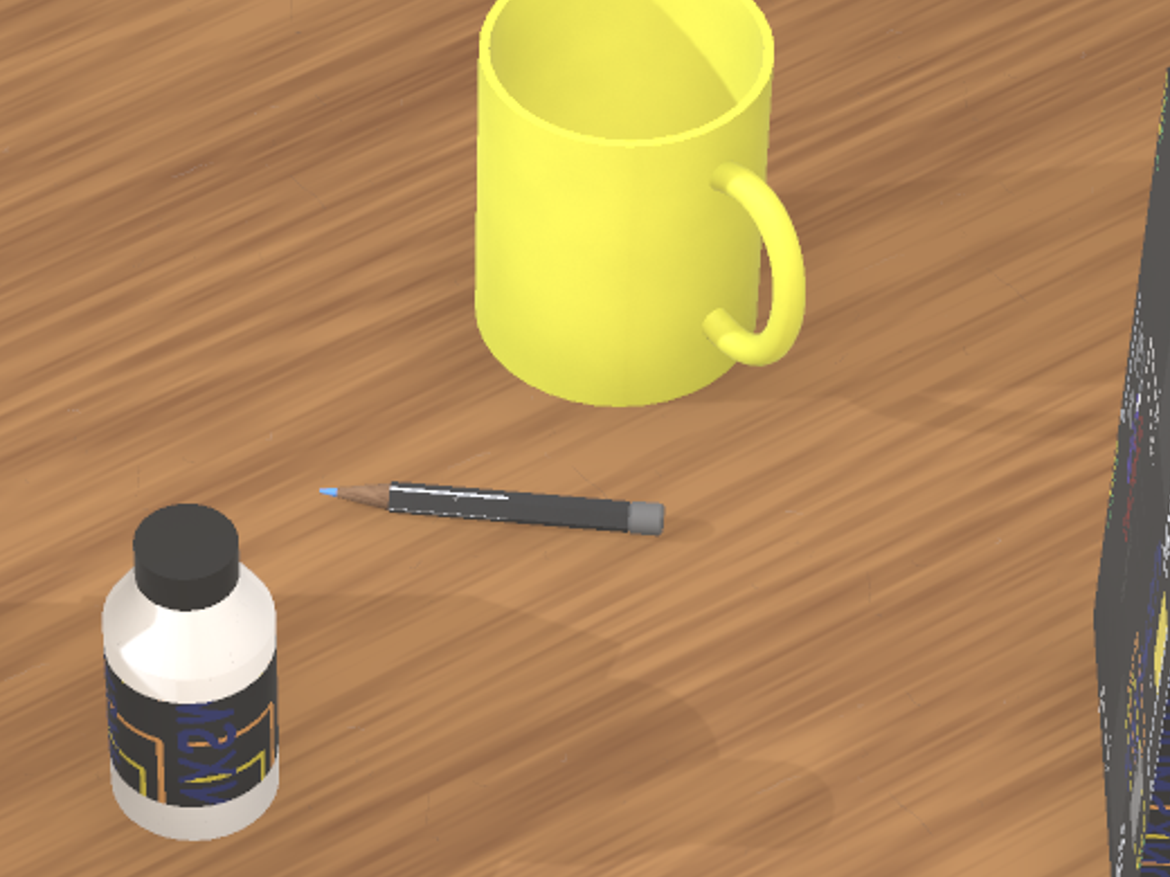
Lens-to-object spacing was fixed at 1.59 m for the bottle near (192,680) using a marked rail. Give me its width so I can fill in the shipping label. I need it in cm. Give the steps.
Distance from the camera ≈ 159.0 cm, as given
Endpoints: (106, 674), (274, 669)
Size in pixels = √((274 − 106)² + (674 − 669)²) = 168 px
Focal length ≈ 5530 px
True size = distance from the camera × size in pixels ÷ focal length = 159.0 × 168 ÷ 5530 = 4.8 cm
